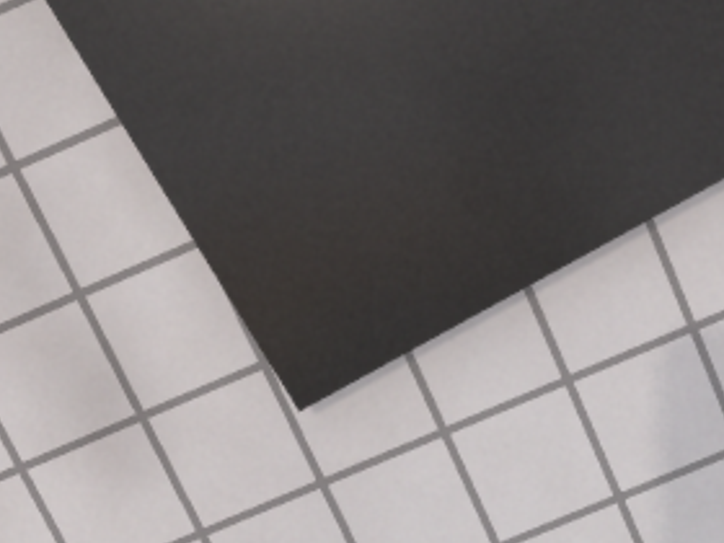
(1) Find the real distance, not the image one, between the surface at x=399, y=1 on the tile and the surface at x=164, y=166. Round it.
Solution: 4 cm
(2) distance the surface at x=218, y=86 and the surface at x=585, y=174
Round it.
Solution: I'd say 5 cm.
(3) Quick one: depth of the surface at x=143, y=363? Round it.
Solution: The depth is 15 cm.
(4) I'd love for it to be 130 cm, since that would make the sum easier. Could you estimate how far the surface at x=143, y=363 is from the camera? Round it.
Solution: Maybe 15 cm.
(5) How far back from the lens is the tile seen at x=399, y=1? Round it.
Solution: 13 cm or so.
